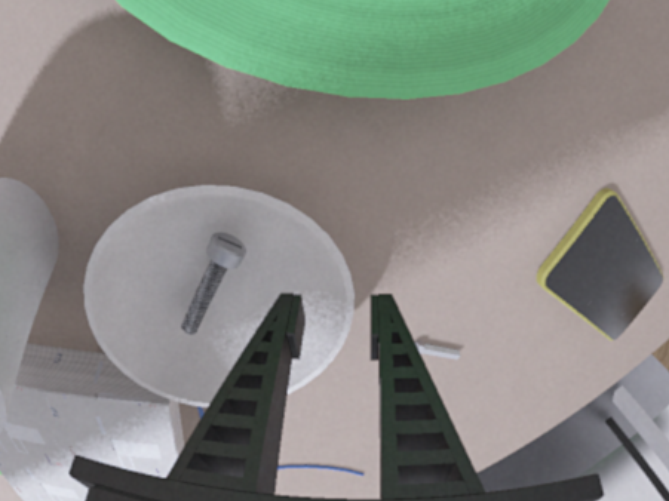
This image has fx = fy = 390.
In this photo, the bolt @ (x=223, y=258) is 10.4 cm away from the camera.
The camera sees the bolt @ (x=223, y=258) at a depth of 10.4 cm.
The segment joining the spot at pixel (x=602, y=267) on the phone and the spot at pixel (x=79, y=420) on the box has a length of 23.6 cm.
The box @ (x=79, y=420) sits 11.2 cm from the camera.
